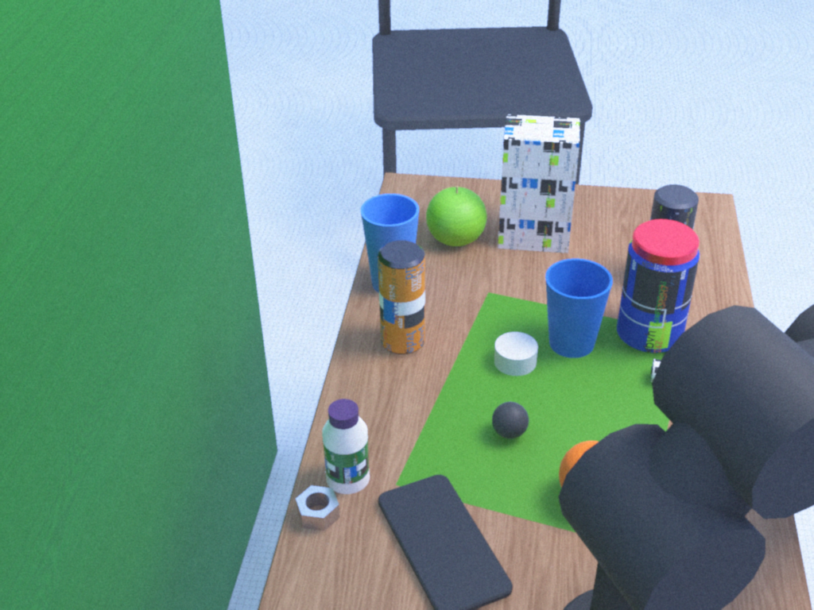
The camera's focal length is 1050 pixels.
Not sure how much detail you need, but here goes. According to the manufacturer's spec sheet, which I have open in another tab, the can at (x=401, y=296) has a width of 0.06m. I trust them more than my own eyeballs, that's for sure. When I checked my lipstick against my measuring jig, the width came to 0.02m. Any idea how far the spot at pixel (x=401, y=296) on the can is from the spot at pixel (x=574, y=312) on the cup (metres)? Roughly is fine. 0.23
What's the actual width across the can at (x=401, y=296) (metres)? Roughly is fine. 0.06
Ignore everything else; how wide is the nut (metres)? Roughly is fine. 0.05
